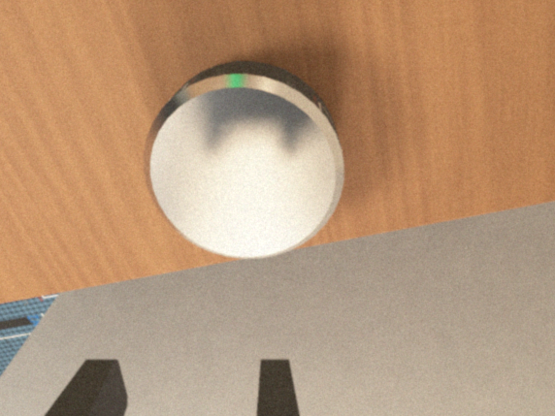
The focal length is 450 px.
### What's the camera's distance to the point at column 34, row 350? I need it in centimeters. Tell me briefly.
Around 64.2 cm.

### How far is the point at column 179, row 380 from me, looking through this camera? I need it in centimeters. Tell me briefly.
About 52.5 cm from the camera.

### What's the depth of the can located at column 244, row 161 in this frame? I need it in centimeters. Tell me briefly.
Estimated at 18.4 cm.

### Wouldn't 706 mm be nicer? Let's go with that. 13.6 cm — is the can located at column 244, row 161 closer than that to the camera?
No.

